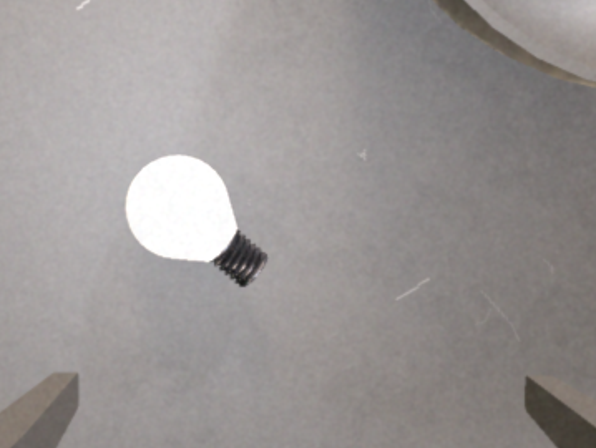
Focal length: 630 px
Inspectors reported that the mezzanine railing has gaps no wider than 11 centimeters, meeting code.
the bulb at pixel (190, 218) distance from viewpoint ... 16 centimeters
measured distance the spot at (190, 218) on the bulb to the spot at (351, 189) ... 6 centimeters
